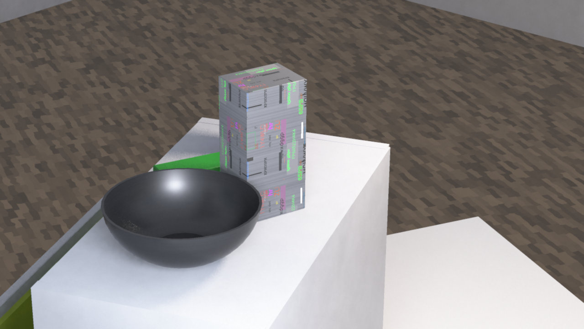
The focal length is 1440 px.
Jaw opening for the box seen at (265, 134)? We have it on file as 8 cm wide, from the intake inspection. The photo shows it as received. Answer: 8 cm
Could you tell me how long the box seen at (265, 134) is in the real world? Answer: 14 cm
